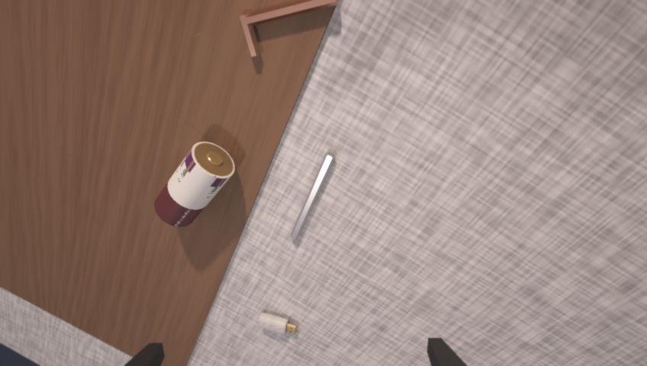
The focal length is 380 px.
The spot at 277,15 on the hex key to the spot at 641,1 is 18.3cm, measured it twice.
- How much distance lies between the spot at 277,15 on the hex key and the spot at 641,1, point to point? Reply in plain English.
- Based on your figure, 18.3cm.
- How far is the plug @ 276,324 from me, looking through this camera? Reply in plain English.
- 34.6cm from the camera.
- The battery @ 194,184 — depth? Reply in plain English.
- The camera is 25.9cm from the battery @ 194,184.
